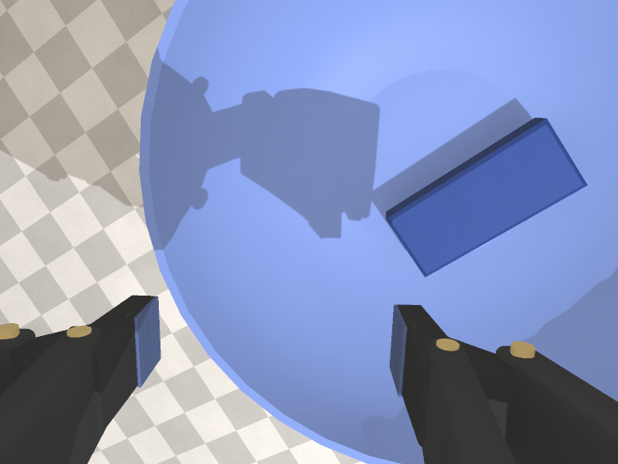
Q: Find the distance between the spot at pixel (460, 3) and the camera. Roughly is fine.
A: 15 centimeters
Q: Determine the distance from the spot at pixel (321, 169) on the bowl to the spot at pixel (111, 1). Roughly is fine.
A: 11 centimeters
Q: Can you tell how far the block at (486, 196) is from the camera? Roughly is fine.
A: 15 centimeters
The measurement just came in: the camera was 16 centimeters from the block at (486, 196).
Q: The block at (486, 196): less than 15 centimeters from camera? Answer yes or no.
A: no
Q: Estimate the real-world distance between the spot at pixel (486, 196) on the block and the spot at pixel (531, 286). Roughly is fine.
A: 4 centimeters
